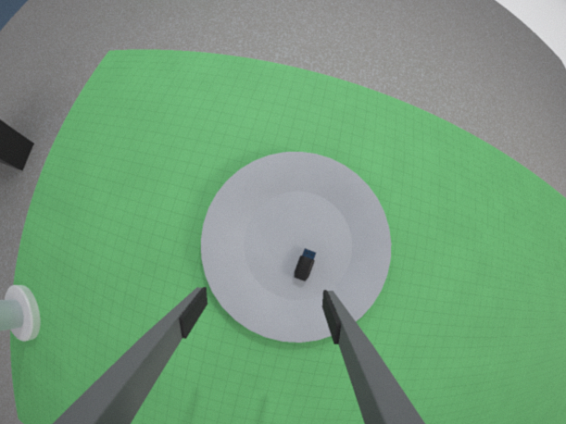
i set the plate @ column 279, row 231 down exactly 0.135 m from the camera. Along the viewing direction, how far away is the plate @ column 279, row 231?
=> 0.135 m
